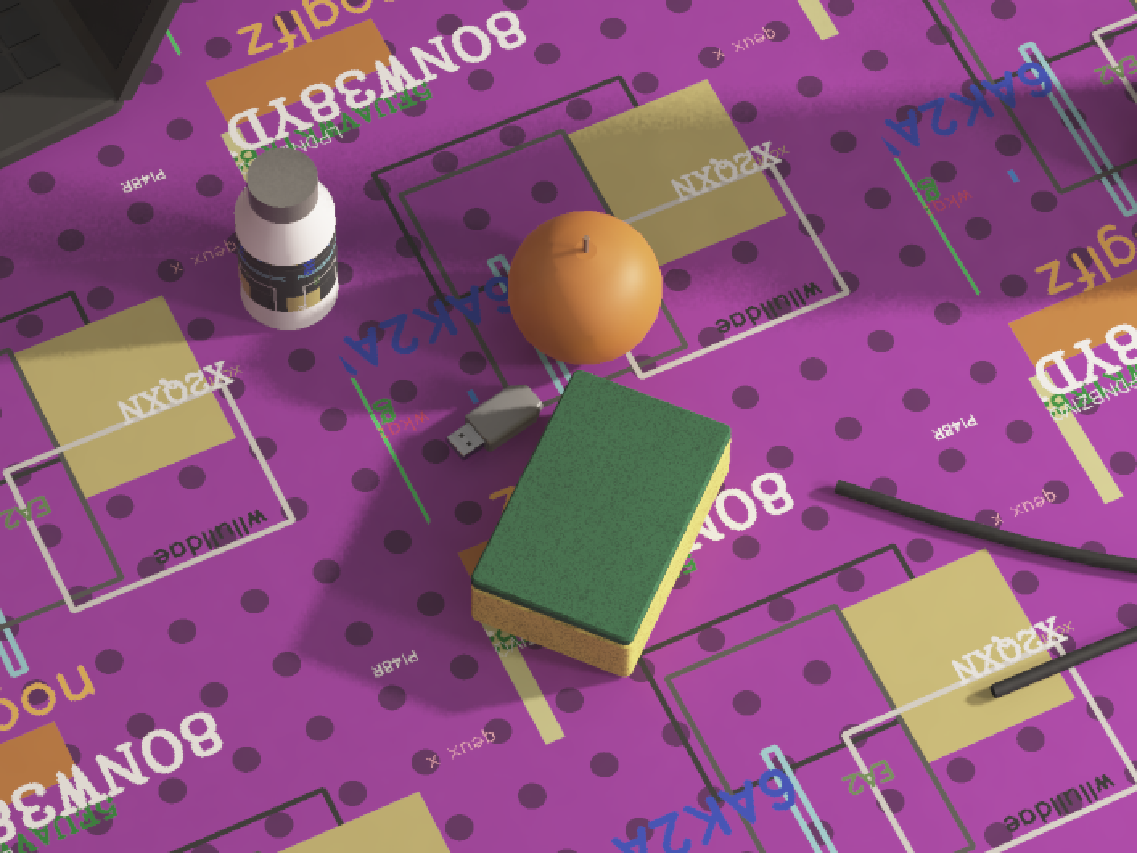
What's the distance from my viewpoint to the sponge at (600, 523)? 2.17 m
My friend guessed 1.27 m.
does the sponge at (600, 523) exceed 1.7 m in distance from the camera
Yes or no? Yes
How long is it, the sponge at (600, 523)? 0.12 m
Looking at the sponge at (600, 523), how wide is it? 0.08 m
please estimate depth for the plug 2.22 m
